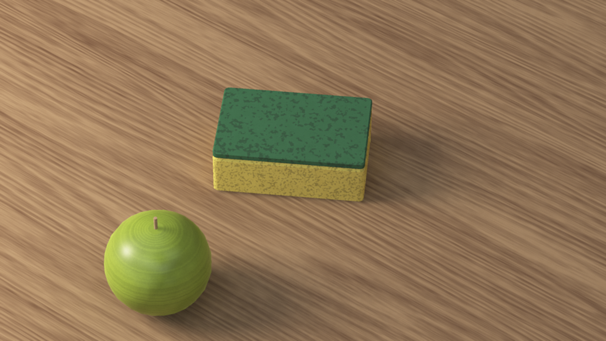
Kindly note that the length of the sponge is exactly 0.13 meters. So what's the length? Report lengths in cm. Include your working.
Physical size ≈ 13.0 cm (as stated)
There's nothing to calculate: the length is 13.0 cm.
